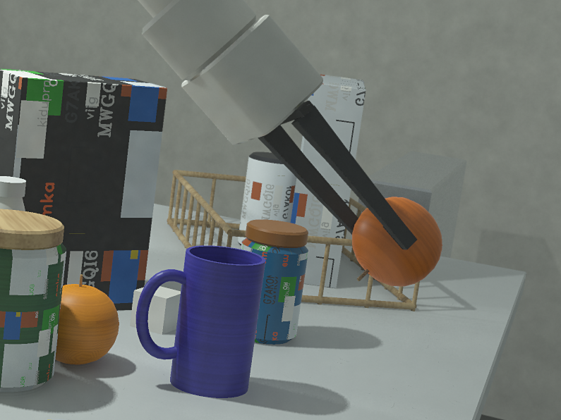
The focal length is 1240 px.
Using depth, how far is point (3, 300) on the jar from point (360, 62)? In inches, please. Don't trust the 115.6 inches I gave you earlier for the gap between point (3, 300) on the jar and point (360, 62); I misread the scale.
93.7 inches.
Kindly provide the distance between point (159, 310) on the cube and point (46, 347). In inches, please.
8.3 inches.
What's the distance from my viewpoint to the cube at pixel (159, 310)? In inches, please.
45.7 inches.
